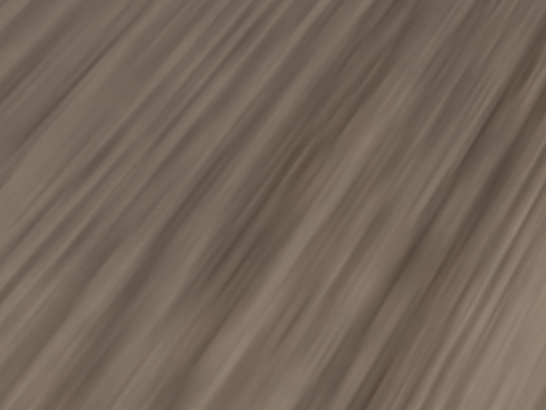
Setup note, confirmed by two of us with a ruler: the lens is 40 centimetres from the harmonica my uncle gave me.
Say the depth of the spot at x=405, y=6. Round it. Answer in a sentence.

I'd estimate 42 centimetres.

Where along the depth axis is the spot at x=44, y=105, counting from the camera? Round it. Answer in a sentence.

It's 33 centimetres away.

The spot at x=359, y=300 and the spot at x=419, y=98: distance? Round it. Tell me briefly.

Roughly 10 centimetres in a straight line.

